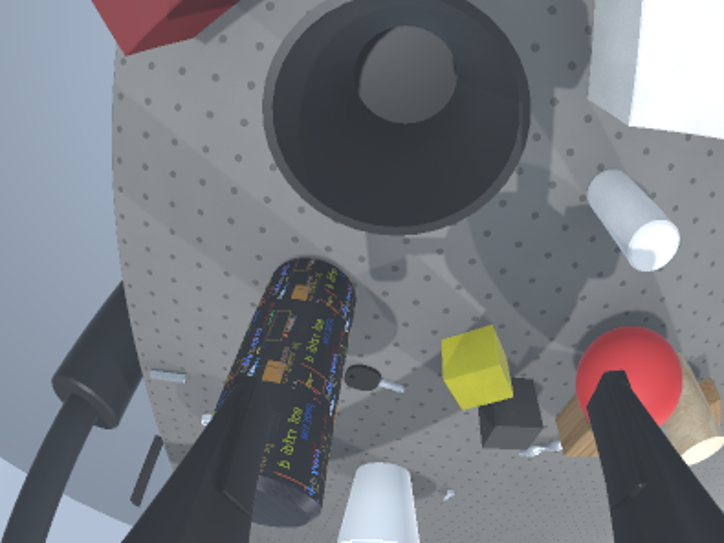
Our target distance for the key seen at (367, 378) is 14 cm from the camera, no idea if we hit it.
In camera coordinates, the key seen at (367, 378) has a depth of 28 cm.
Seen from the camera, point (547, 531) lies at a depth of 48 cm.
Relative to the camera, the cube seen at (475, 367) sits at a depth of 22 cm.
